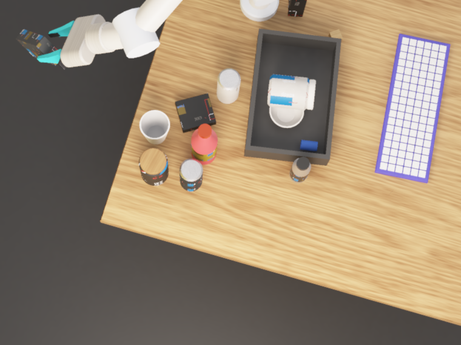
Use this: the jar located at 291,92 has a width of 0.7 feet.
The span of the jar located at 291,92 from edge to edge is 0.7 feet.
